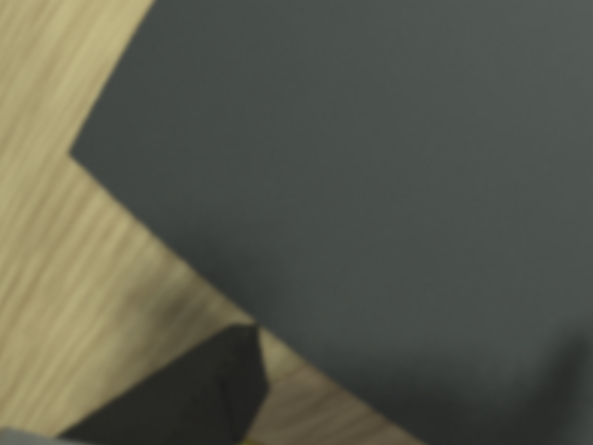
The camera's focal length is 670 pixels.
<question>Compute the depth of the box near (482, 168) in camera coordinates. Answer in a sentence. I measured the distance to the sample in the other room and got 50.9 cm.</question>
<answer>I'd estimate 16.1 cm.</answer>
